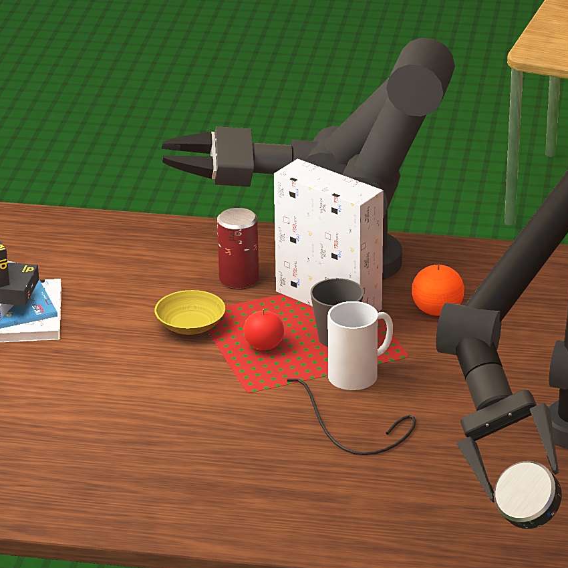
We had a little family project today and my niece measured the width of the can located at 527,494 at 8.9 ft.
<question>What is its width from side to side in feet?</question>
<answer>About 0.3 ft, going by the photo. Is 8.9 ft a typo?</answer>
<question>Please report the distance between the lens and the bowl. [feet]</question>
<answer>11.7 ft</answer>
